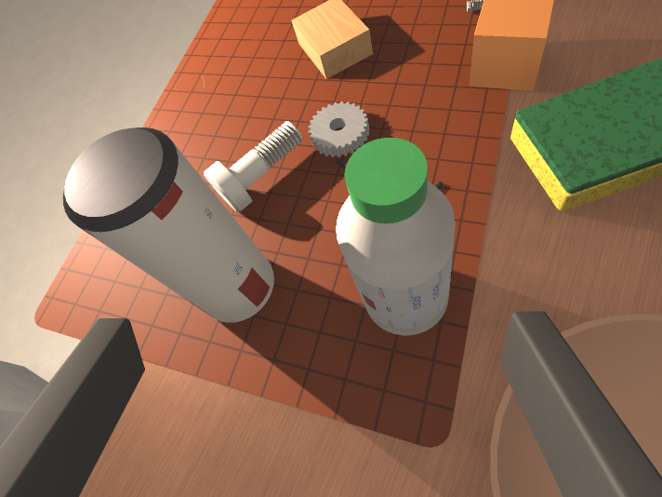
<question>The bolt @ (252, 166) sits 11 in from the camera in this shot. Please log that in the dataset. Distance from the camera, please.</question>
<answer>11 in</answer>
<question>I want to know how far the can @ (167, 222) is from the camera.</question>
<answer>About 6.5 in</answer>
